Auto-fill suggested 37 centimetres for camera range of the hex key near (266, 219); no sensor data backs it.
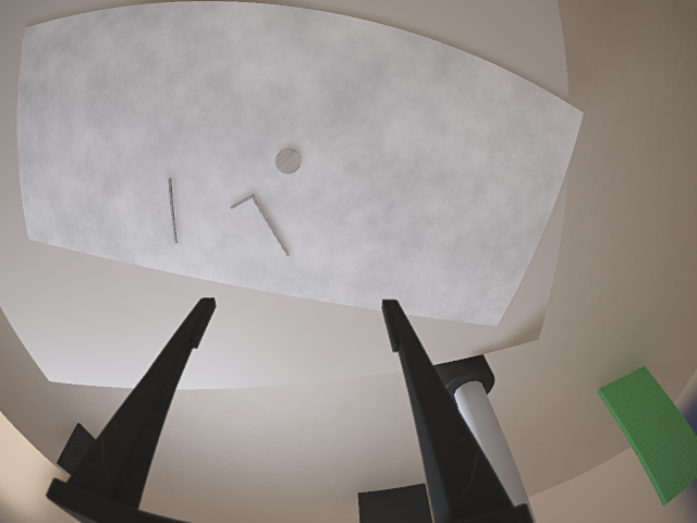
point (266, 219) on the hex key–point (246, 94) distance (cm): 12
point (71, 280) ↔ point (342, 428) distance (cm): 172
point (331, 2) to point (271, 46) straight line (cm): 7
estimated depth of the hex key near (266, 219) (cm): 31
